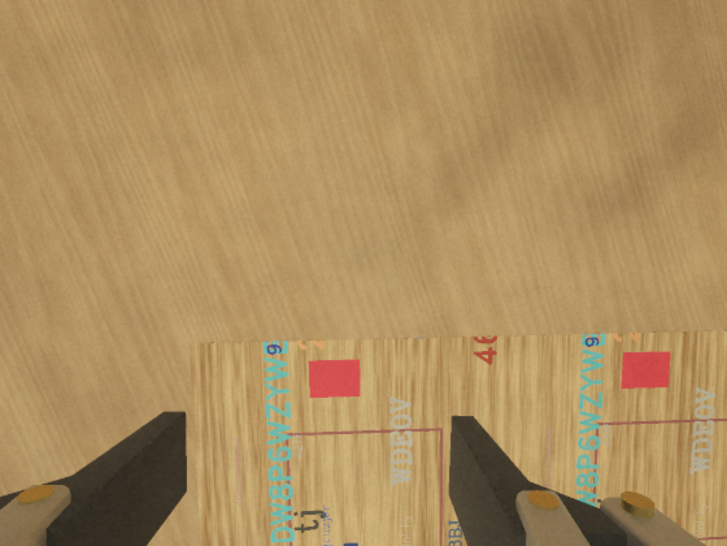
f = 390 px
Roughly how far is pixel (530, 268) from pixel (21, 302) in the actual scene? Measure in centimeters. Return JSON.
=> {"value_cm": 22.9}
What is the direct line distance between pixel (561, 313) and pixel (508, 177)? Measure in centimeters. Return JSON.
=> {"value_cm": 6.9}
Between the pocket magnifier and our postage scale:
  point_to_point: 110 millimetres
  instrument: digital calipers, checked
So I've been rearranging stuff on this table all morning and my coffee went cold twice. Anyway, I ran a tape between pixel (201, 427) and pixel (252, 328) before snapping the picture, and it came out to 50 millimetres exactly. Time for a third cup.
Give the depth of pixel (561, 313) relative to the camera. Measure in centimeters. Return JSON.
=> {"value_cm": 17.6}
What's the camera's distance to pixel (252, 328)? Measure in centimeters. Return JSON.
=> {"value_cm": 17.1}
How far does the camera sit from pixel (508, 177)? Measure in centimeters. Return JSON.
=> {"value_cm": 17.1}
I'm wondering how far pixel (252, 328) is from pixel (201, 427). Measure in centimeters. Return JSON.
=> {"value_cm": 5}
